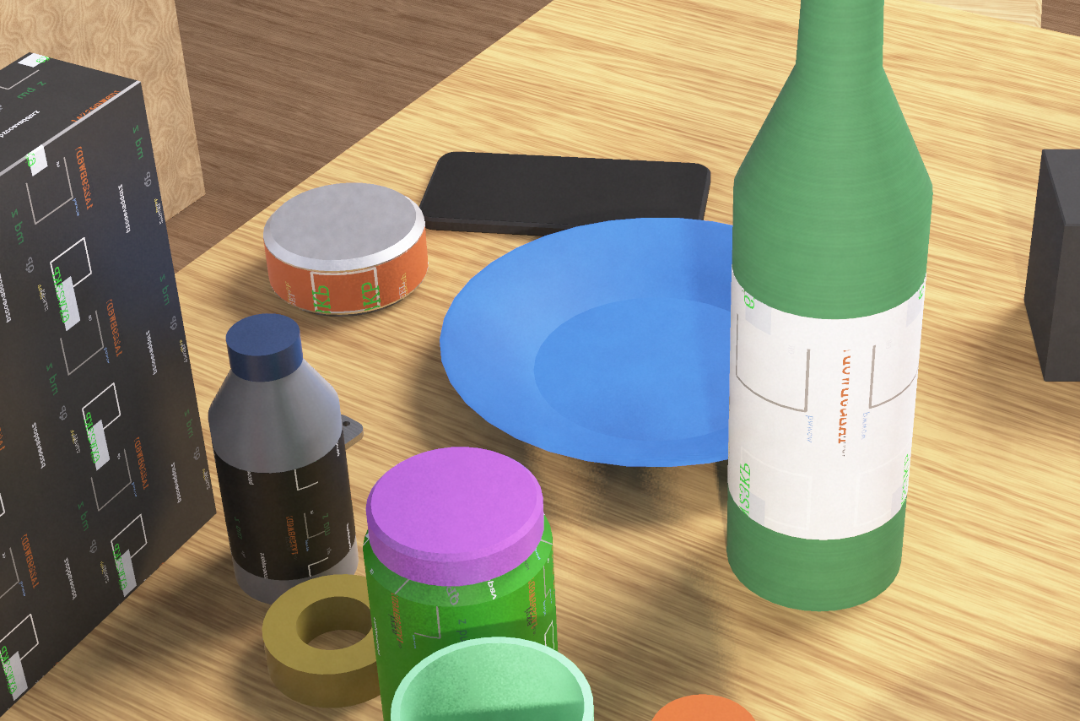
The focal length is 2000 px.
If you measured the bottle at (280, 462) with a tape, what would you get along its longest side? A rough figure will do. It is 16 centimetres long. 16 centimetres
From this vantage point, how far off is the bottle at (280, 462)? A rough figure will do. 110 centimetres
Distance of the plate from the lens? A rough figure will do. 136 centimetres
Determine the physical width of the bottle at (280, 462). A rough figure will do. 7 centimetres
